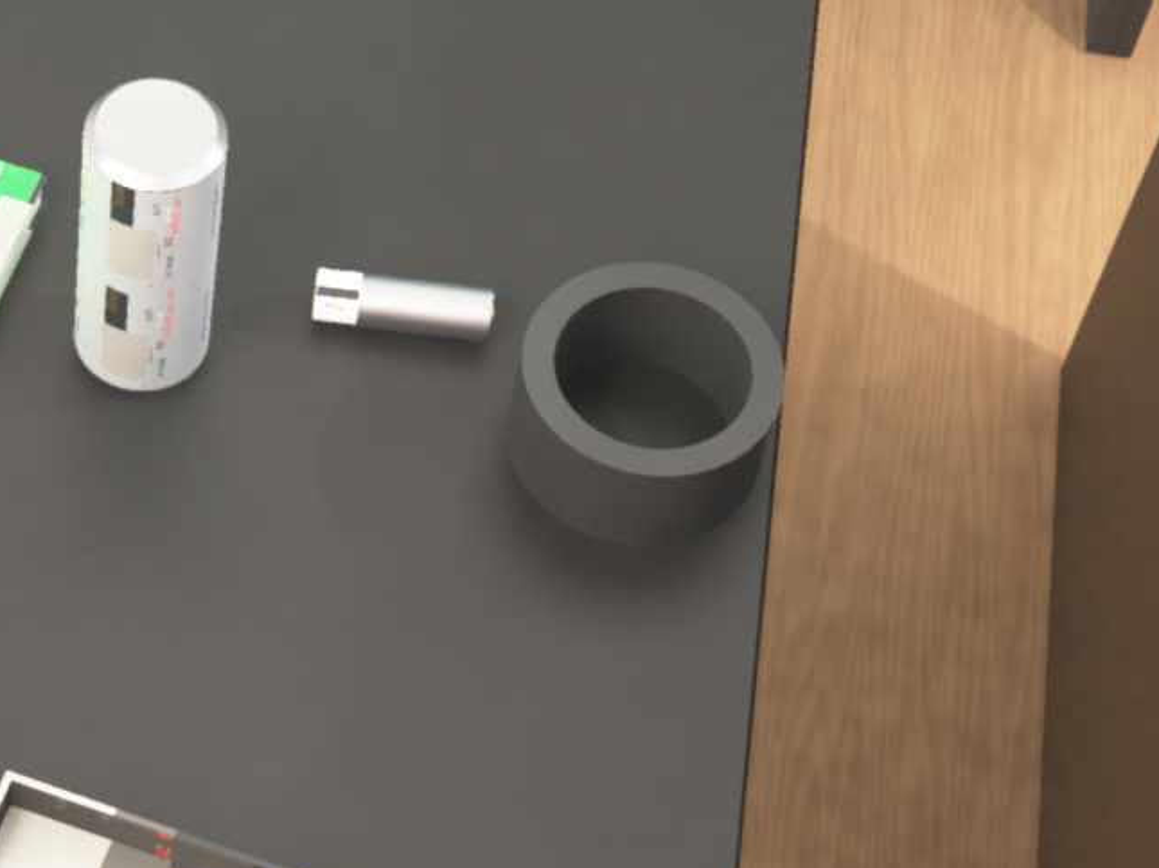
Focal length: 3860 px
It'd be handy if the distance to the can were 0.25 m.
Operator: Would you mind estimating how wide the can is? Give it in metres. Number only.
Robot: 0.05
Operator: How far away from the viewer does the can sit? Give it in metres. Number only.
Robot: 1.43
